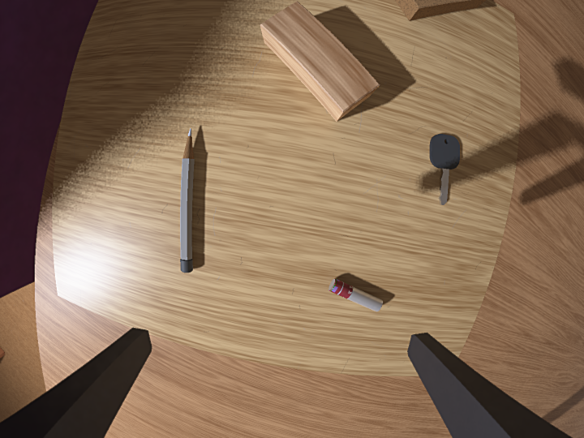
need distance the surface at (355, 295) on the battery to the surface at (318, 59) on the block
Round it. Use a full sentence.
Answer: The distance from the surface at (355, 295) on the battery to the surface at (318, 59) on the block is 0.17 meters.
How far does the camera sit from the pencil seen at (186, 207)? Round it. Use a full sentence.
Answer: The distance from the camera to the pencil seen at (186, 207) is 0.19 meters.
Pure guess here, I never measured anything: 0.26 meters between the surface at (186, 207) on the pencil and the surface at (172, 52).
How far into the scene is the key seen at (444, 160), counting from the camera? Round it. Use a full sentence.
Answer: Along the camera's viewing axis, the key seen at (444, 160) is 0.18 meters out.
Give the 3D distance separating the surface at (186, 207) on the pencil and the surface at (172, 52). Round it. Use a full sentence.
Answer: The surface at (186, 207) on the pencil and the surface at (172, 52) are 0.13 meters apart.
